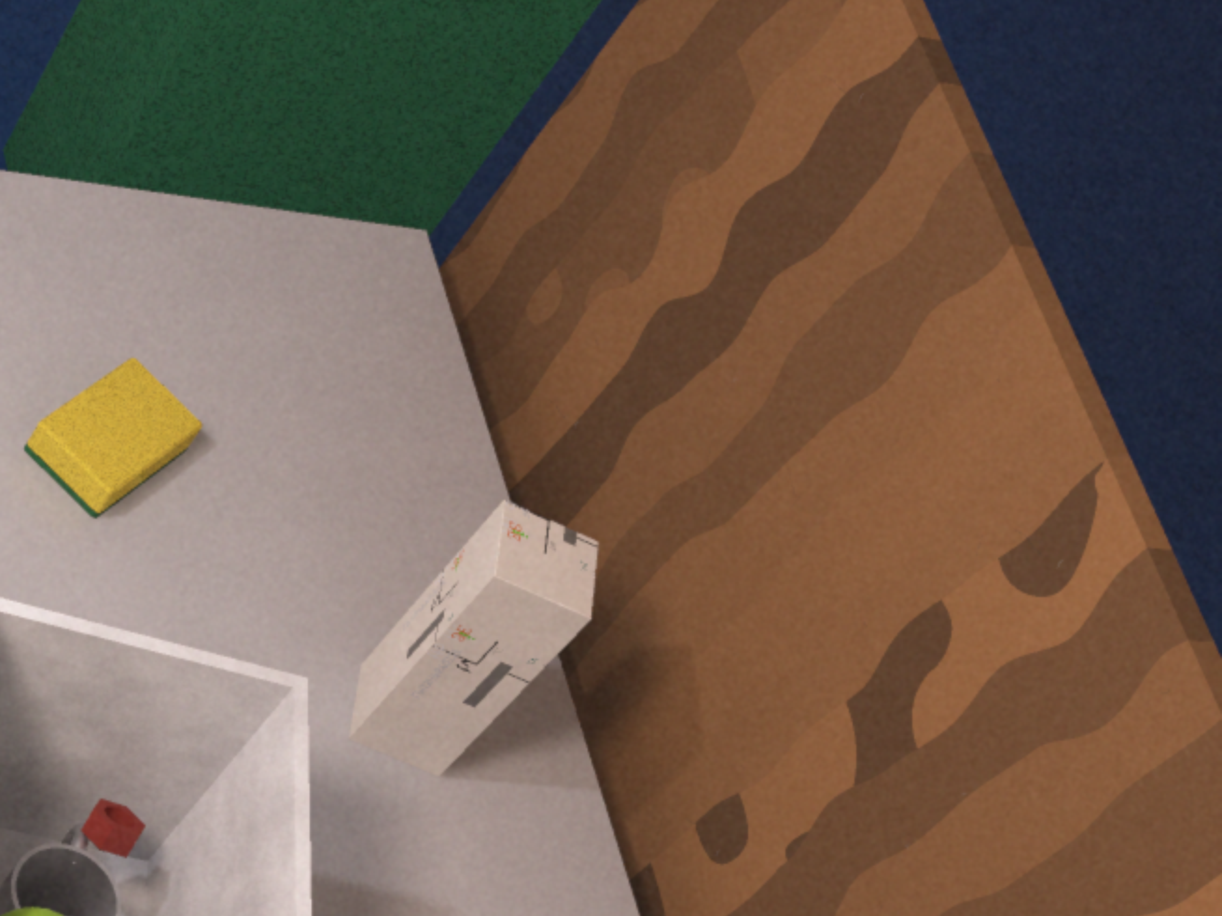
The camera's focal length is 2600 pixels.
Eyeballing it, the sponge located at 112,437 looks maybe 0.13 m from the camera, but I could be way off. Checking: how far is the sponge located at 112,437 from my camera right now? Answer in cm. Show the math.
Actual size ~ 7.9 cm
Endpoints: (80, 393), (146, 481)
Size in the image = sqrt((146 - 80)**2 + (481 - 393)**2) = 110 px
Depth = focal length * actual size / size in the image = 2600 * 7.9 / 110 = 186.7 cm
